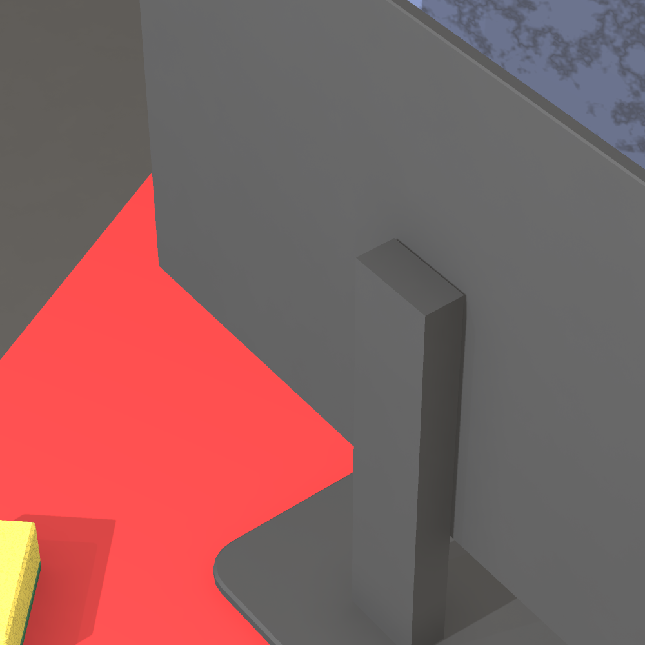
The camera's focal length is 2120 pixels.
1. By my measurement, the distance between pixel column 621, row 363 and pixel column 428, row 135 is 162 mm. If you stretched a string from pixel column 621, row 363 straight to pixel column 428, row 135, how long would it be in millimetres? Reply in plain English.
Straight line: 162 mm.
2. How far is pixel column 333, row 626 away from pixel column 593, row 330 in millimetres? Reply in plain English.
375 mm
